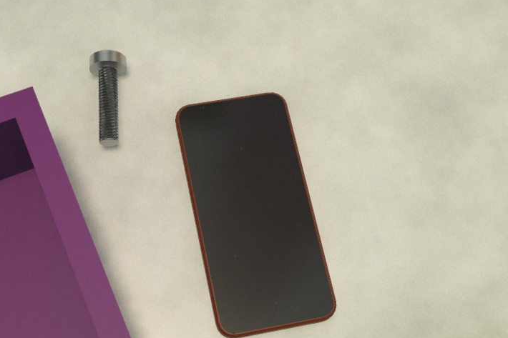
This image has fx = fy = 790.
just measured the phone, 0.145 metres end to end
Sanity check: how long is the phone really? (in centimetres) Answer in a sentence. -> It's 14.5 cm long.
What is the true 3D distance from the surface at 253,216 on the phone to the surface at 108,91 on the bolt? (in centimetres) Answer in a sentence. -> It comes to 11.5 cm.
